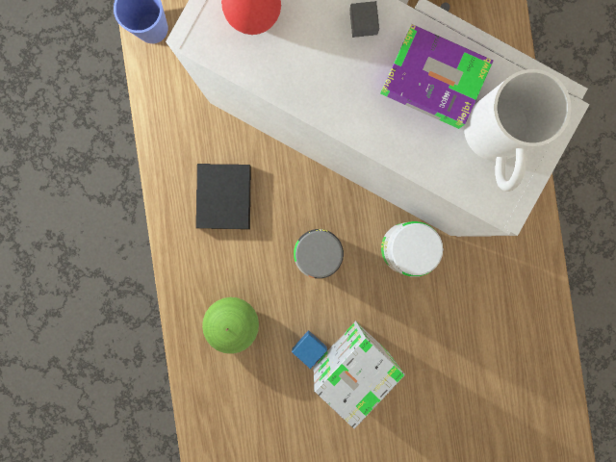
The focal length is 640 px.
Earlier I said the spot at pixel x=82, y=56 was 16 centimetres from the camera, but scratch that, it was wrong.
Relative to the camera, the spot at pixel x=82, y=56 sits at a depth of 164 centimetres.
